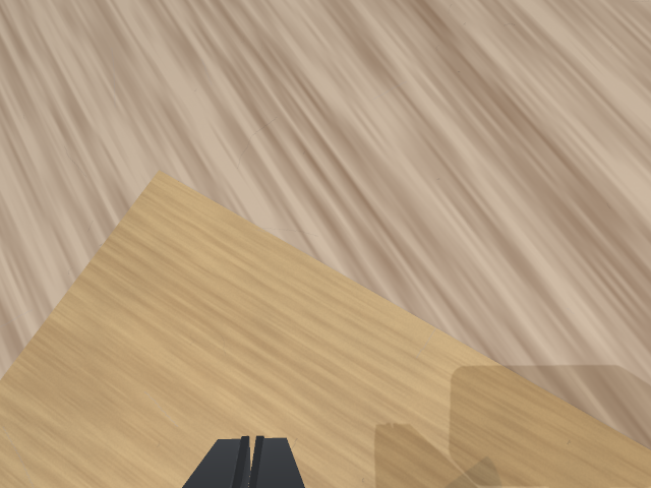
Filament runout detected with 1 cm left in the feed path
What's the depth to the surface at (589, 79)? 30.8 cm
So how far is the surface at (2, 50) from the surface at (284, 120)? 16.6 cm
